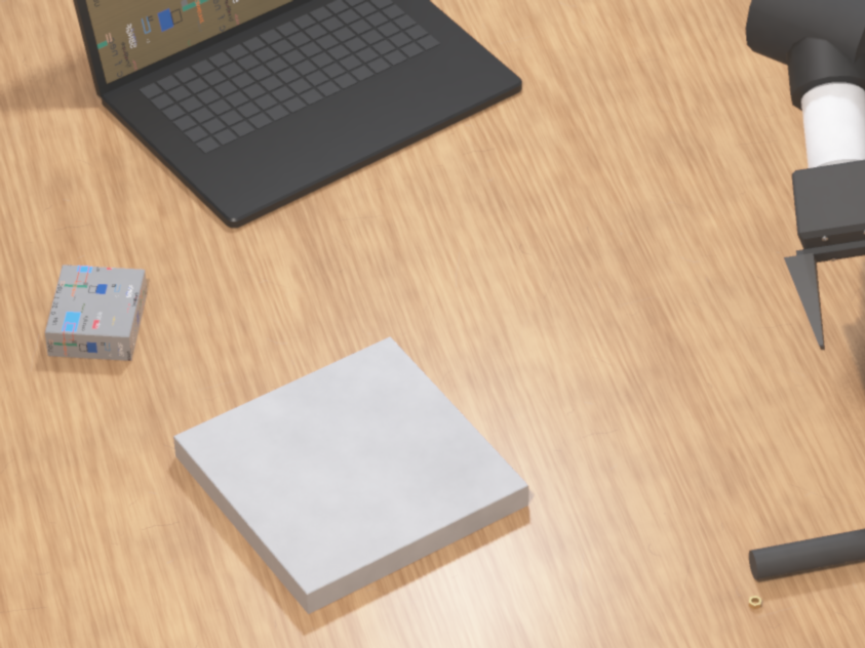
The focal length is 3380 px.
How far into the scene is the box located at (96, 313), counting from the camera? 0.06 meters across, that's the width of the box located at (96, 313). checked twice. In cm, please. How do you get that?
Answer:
True size ≈ 6.0 cm (given)
Edges: (50, 310), (142, 315)
Size in pixels = sqrt((142 - 50)^2 + (315 - 310)^2) = 92 px
Depth = focal length * true size / size in pixels = 3380 * 6.0 / 92 = 220.4 cm
